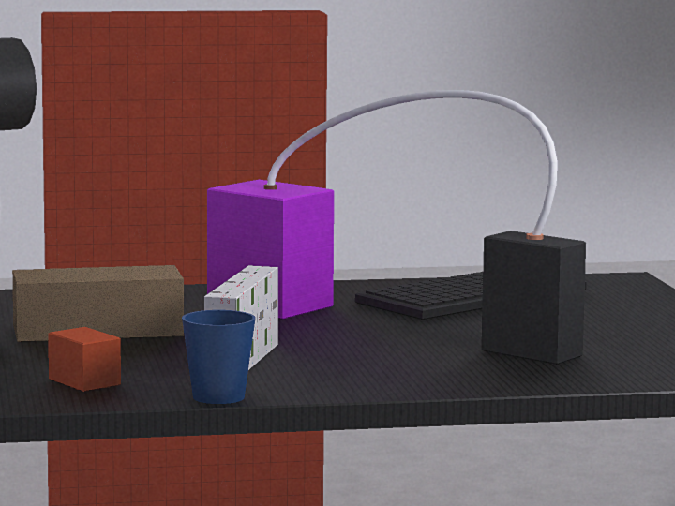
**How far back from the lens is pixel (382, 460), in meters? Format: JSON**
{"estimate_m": 5.08}

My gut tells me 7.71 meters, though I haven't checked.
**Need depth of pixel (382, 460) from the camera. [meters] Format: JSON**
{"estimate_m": 5.08}

